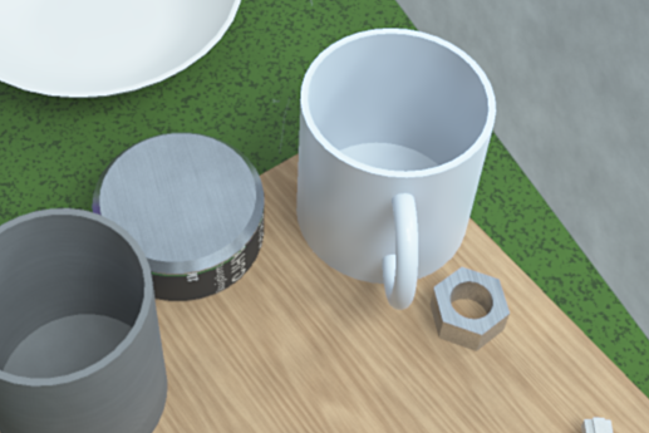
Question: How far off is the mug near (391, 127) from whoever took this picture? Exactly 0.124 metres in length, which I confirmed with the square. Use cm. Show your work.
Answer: Physical size = 12.4 cm (as stated)
Edge pixels: (353, 276), (416, 32)
Size in pixels = sqrt((416 - 353)^2 + (276 - 32)^2) = 252 px
Focal length: about 1100 px
Depth = focal length * physical size / size in pixels = 1100 * 12.4 / 252 = 54.1 cm
